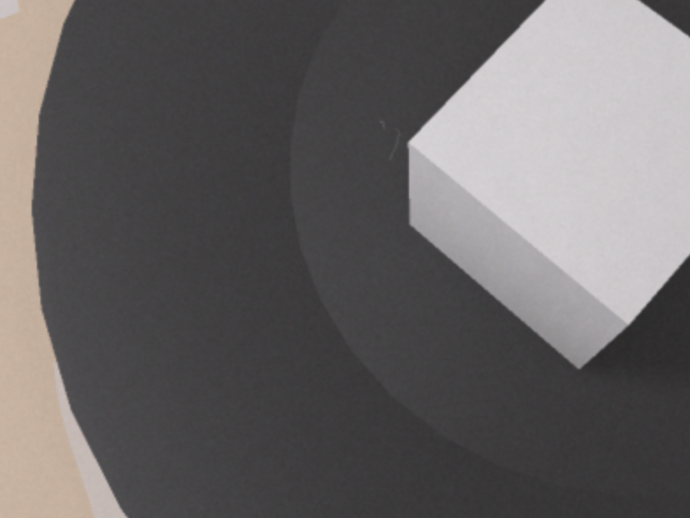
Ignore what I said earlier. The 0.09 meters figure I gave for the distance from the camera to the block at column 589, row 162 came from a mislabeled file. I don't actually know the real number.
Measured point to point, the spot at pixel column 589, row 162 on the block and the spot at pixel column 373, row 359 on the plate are 0.06 meters apart.
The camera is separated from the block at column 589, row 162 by 0.14 meters.
